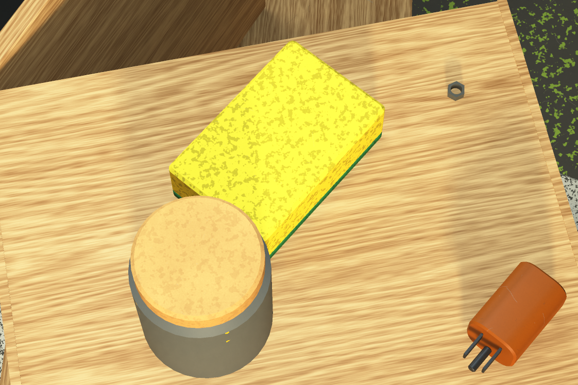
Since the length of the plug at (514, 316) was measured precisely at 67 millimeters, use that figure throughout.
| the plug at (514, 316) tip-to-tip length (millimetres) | 67 |
